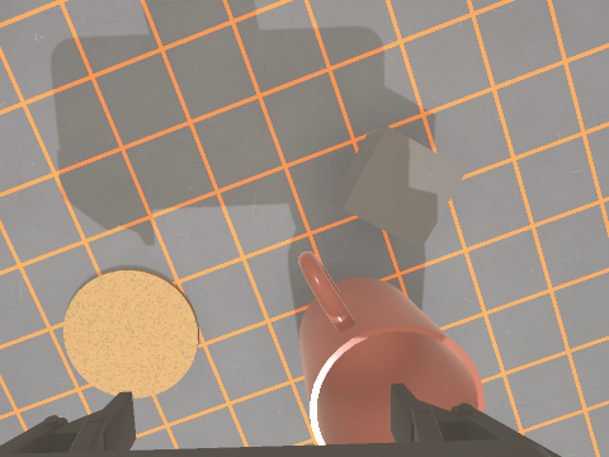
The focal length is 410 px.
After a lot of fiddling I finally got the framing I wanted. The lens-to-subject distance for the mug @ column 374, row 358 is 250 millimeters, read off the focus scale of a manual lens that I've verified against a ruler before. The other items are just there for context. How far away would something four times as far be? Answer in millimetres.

1000 millimeters.

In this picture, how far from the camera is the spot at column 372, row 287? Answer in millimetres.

225 millimeters.

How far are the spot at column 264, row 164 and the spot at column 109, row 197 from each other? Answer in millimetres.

91 millimeters.

